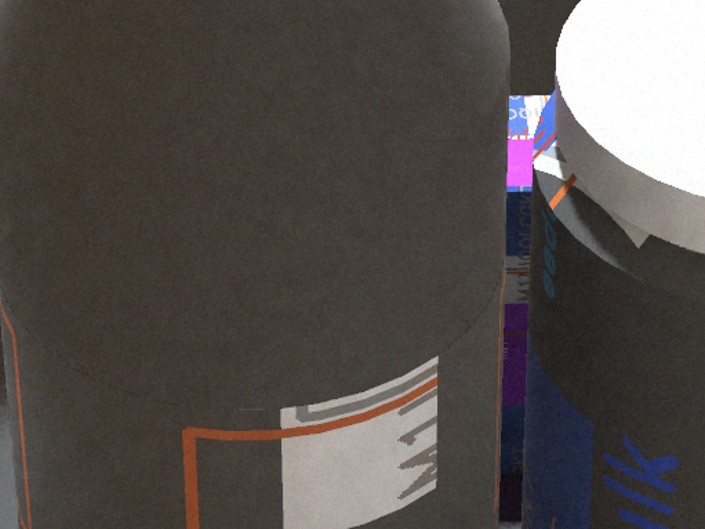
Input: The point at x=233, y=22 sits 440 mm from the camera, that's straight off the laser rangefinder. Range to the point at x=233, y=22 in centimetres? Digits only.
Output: 44
